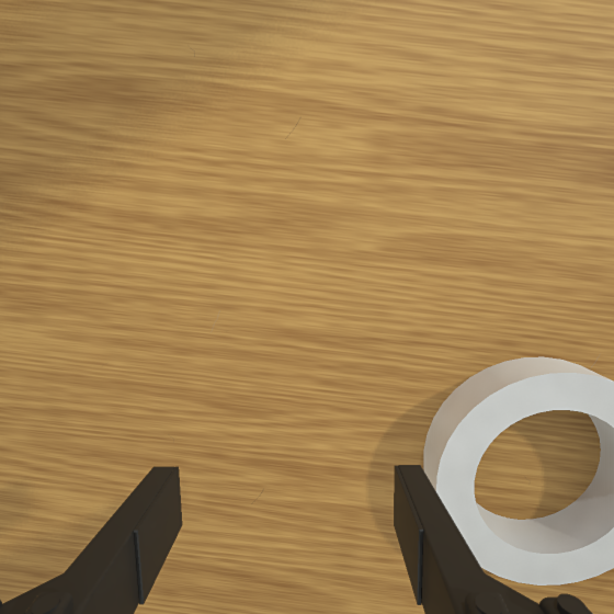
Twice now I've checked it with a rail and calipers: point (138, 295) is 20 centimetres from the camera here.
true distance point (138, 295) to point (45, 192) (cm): 7
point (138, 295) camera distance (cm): 20
